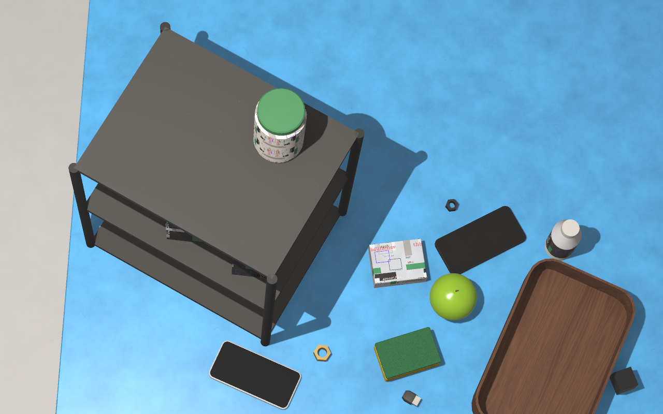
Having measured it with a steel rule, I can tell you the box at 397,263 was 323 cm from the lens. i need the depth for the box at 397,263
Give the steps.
Distance from the camera ~ 323.0 cm (your figure)
No estimate is needed, so the answer is 323.0 cm.
